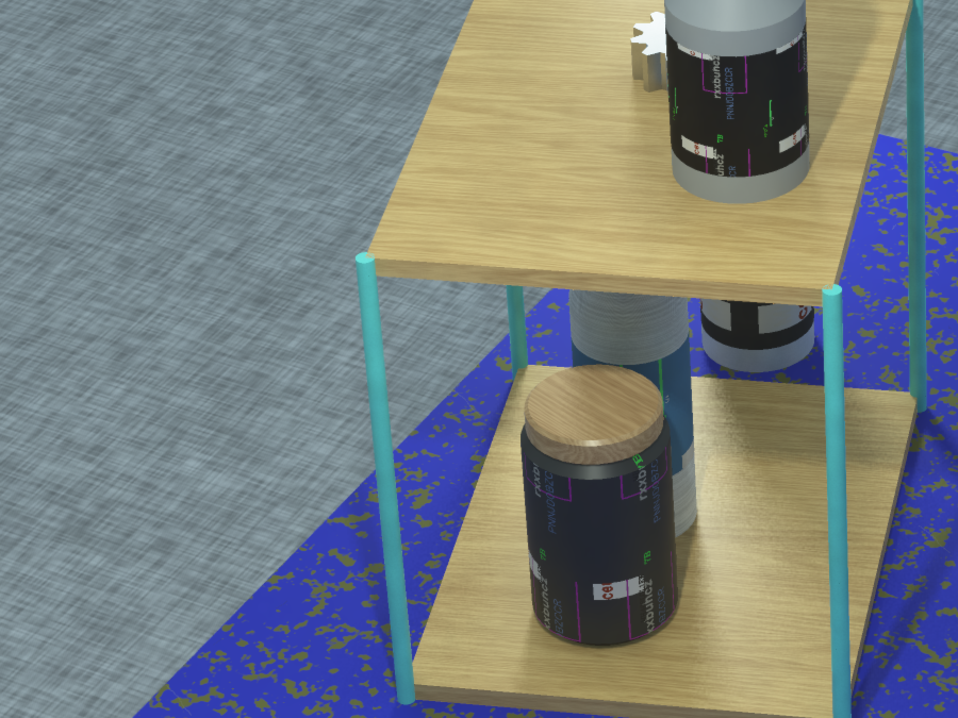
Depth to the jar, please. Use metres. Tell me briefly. Roughly 2.2 m from the viewpoint.
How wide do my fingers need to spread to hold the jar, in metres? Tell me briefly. The jar: about 0.07 m.
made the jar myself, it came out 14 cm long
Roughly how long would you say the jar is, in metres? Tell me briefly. According to the information above, 0.14 m.
